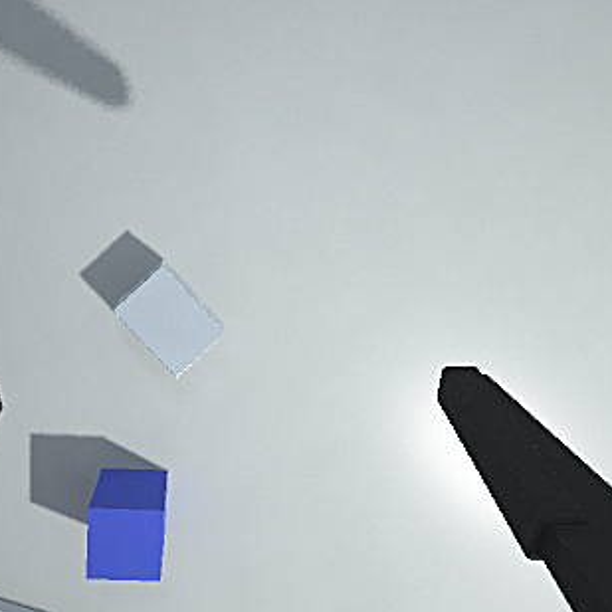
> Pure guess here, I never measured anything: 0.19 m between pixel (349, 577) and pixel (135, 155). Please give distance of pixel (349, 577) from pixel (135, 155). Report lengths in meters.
0.203
